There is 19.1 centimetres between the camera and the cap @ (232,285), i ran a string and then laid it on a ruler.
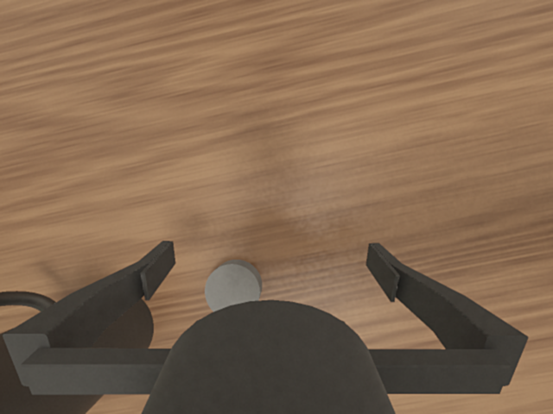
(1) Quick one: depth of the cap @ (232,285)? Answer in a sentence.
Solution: The answer is 19.1 centimetres.
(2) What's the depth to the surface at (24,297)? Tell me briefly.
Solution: Depth: 18.1 centimetres.
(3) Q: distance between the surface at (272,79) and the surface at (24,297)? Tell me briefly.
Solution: 24.9 centimetres
